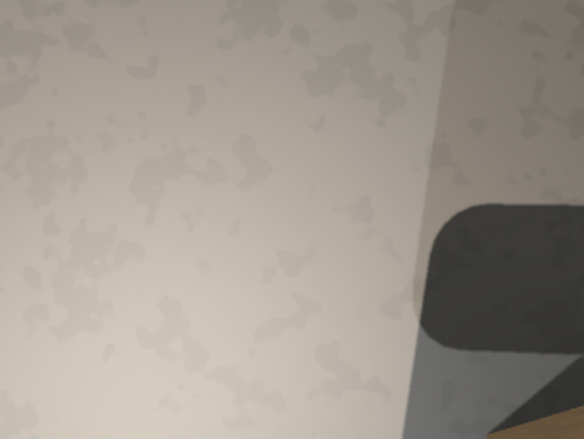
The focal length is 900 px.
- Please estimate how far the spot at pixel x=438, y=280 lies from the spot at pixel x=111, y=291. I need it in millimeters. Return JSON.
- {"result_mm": 75}
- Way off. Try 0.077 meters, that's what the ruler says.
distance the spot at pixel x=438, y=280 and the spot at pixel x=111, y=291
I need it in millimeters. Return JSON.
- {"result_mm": 77}
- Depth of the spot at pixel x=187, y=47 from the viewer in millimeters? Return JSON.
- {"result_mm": 209}
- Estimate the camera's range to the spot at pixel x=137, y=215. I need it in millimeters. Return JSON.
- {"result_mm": 216}
